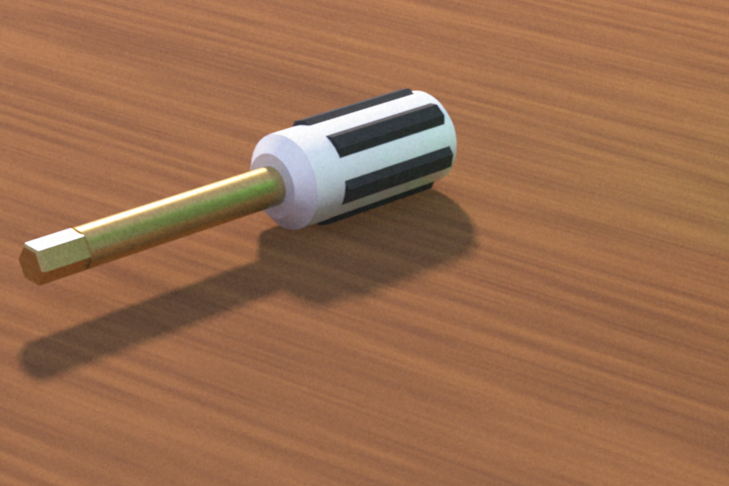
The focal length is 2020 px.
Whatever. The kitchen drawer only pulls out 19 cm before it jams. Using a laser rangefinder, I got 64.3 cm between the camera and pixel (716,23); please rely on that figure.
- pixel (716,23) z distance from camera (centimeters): 64.3
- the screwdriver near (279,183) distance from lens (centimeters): 47
